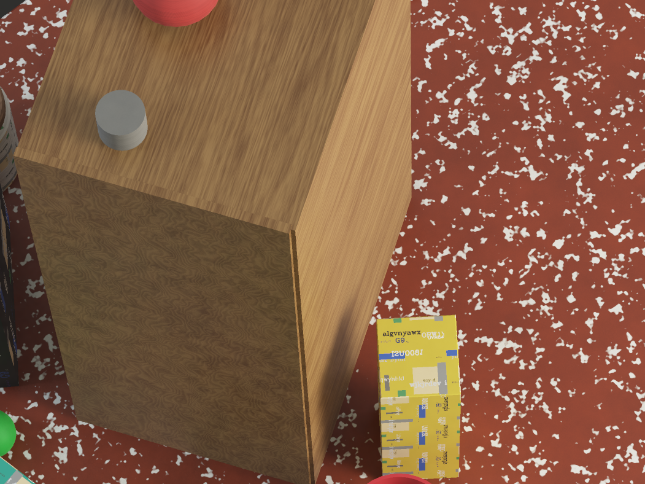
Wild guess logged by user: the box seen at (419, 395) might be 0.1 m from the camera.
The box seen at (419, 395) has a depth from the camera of 3.07 m.
